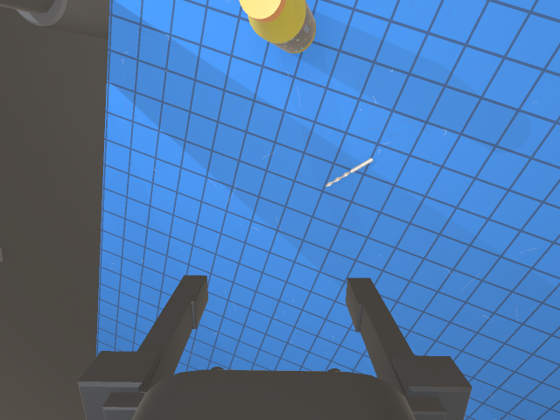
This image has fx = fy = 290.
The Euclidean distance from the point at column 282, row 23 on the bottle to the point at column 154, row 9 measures 21.4 cm.
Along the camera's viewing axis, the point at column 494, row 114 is 31 cm out.
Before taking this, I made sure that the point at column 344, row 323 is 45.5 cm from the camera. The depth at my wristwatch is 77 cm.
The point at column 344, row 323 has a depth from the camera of 45.5 cm.
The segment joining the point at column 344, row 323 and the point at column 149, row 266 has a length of 33.2 cm.
